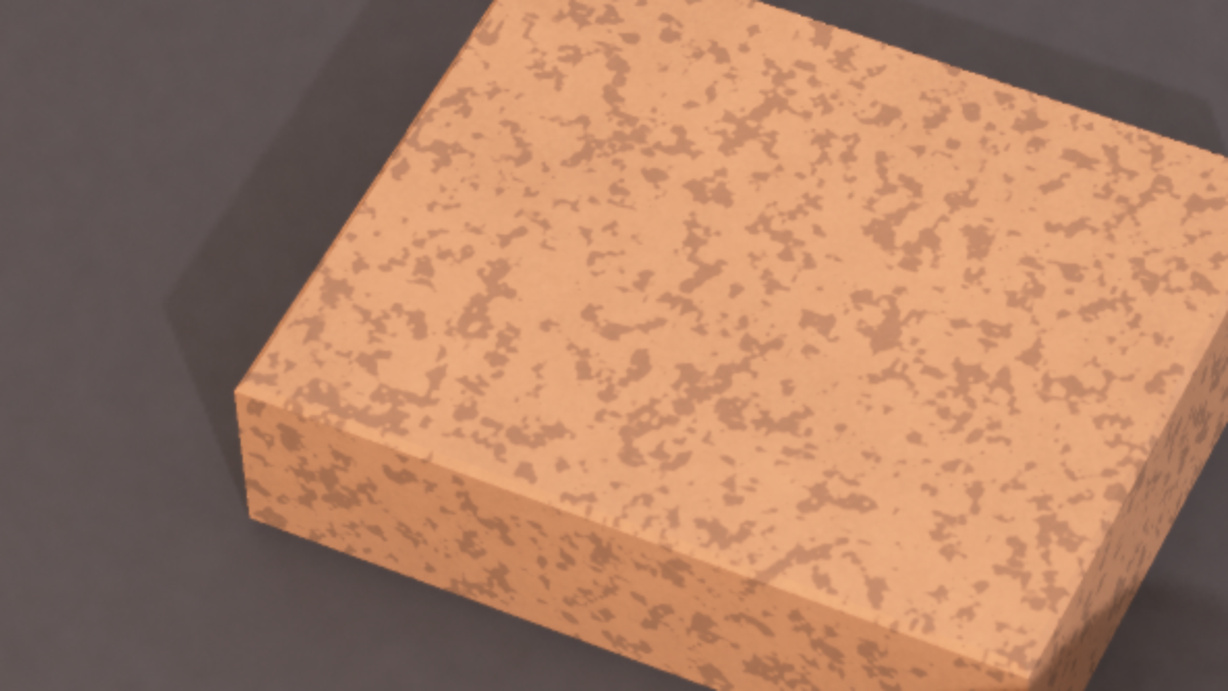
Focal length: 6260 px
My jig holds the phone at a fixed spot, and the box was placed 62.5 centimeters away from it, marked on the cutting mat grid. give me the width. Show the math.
Distance from the camera ≈ 62.5 cm, as given
Endpoints: (364, 198), (1183, 500)
Apparent span = √((1183 - 364)² + (500 - 198)²) = 873 px
Physical span = distance from the camera × apparent span / focal length = 62.5 × 873 / 6260 = 8.7 cm
